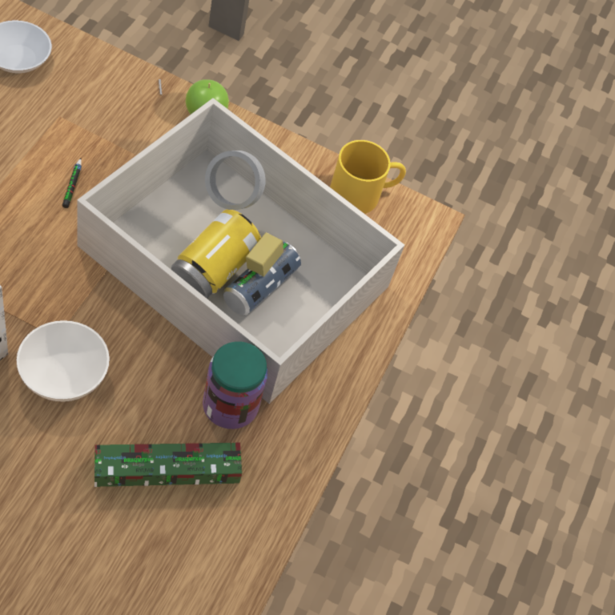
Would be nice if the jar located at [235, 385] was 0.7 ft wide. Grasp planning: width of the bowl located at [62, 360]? 0.4 ft.
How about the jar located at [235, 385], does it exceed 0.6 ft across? No.
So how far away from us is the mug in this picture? 6.8 ft.
